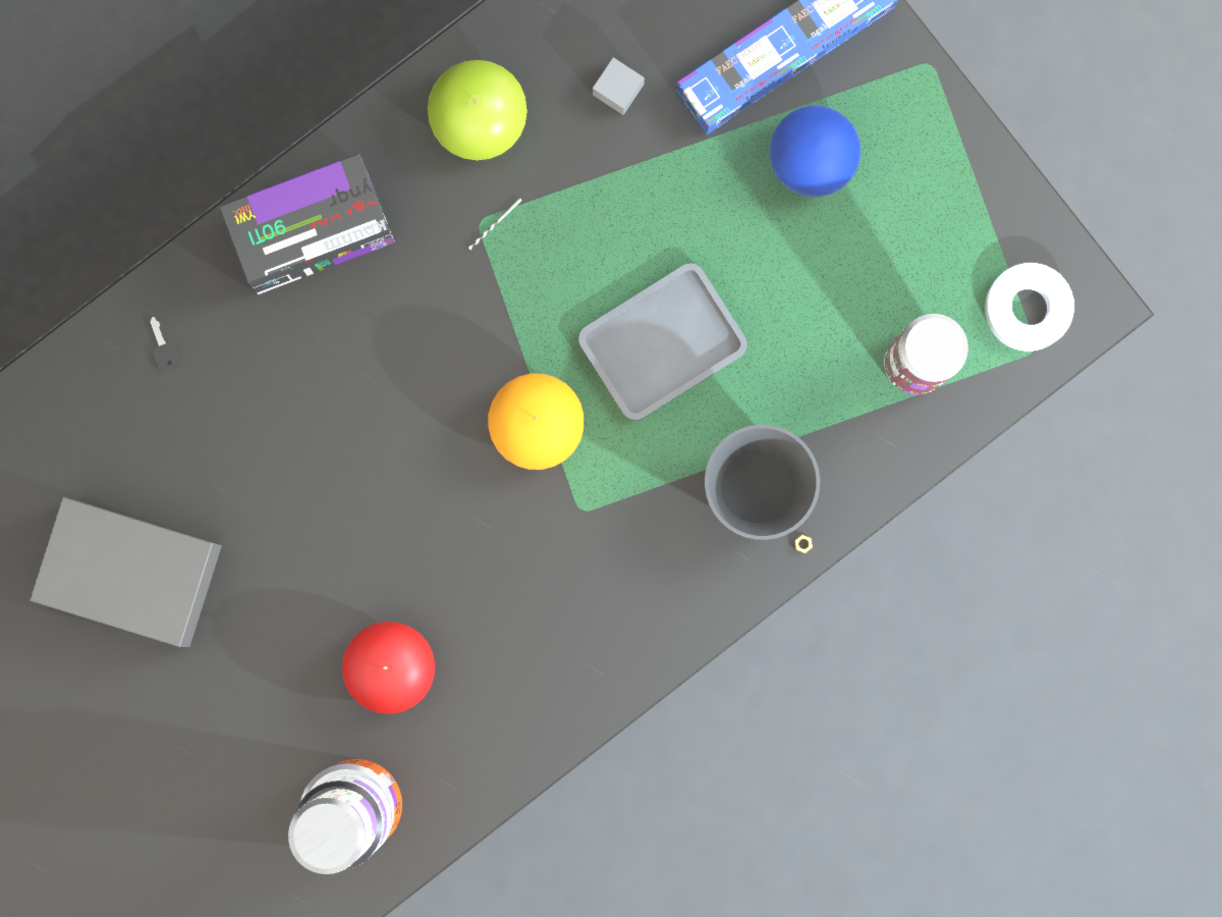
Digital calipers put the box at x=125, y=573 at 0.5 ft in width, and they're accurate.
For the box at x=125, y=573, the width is 0.5 ft.
